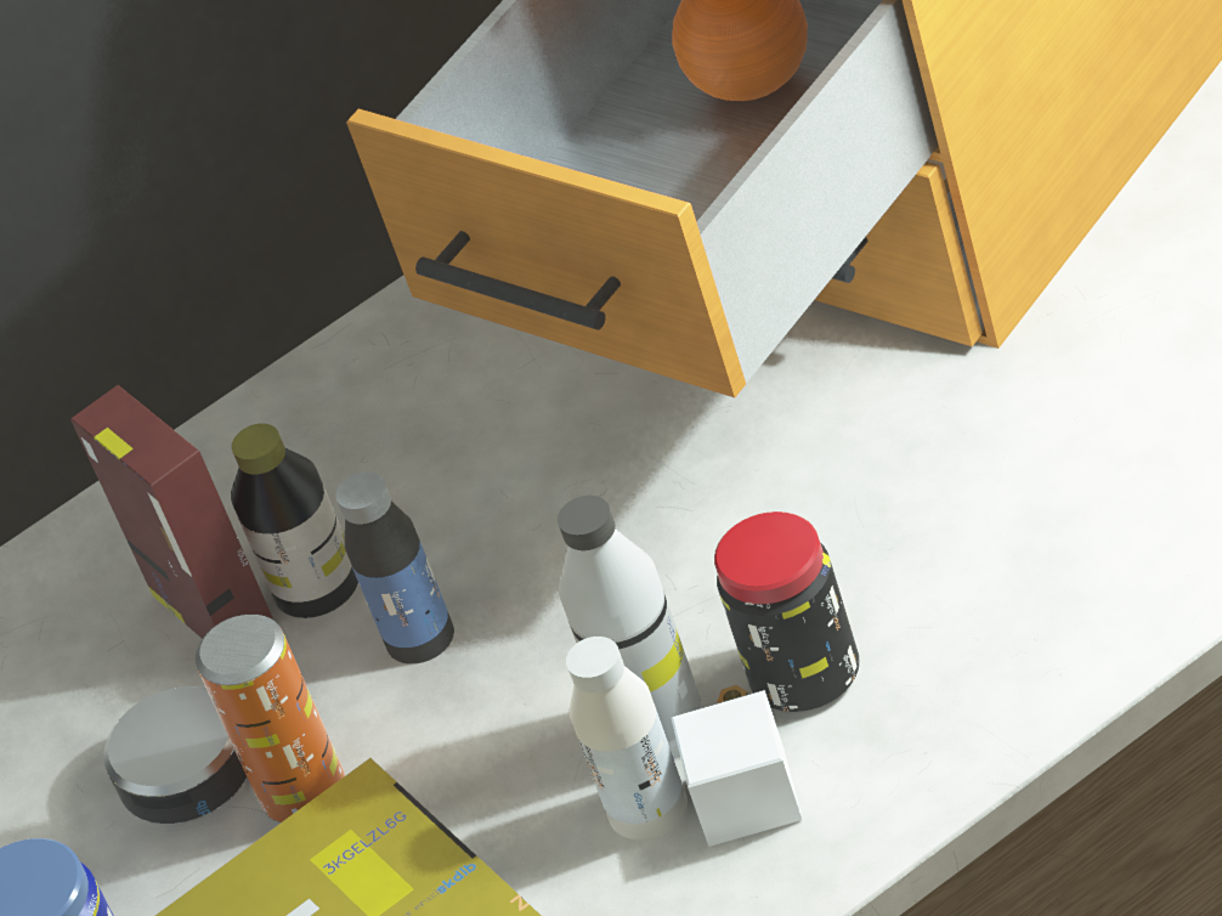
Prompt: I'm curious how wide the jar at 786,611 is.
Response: About 6 centimetres

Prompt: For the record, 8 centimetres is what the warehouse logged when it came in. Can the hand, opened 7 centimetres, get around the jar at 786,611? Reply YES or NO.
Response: NO

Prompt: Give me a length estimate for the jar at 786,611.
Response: About 15 centimetres

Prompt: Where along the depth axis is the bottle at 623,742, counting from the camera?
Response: About 299 centimetres

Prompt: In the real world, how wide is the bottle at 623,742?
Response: About 6 centimetres

